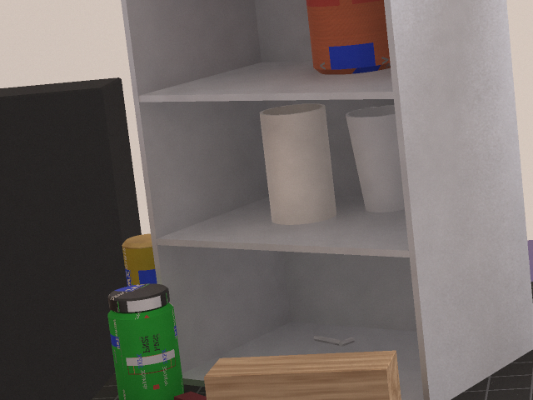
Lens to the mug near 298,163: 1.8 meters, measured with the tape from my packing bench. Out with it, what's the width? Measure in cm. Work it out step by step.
Depth = 180.0 cm, as given
Edges: (266, 167), (330, 160)
Size in pixels = √((330 − 266)² + (167 − 160)²) = 64 px
Focal length ≈ 1770 px
True size = depth × size in pixels / focal length = 180.0 × 64 / 1770 = 6.5 cm
